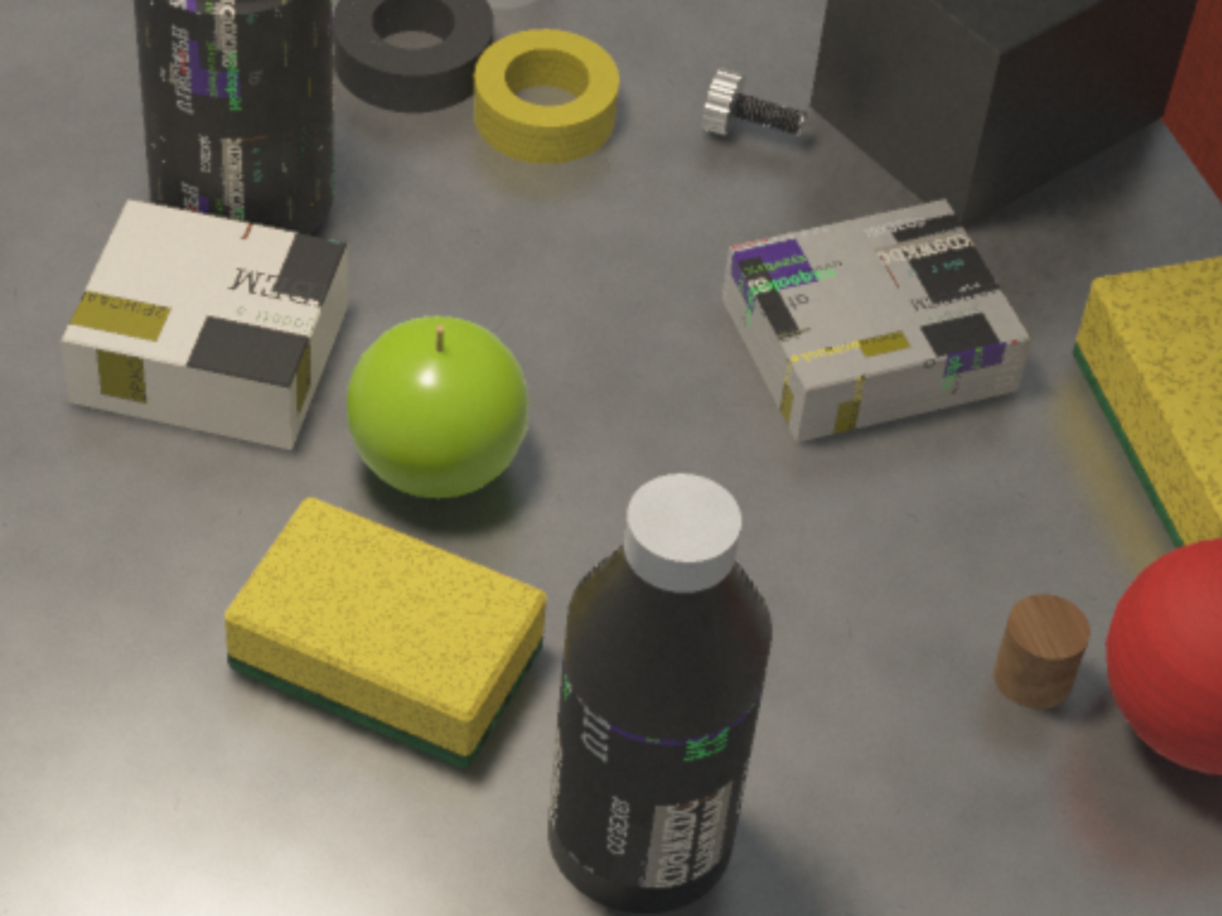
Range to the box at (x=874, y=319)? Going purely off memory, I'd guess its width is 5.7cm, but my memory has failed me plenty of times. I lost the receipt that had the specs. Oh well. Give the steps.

Actual span ≈ 8.9 cm
Opposite edges: (746, 348), (998, 289)
Span in the image = √((998 - 746)² + (348 - 289)²) = 259 px
Focal length ≈ 2800 px
Depth = focal length × actual span / span in the image = 2800 × 8.9 / 259 = 96.2 cm
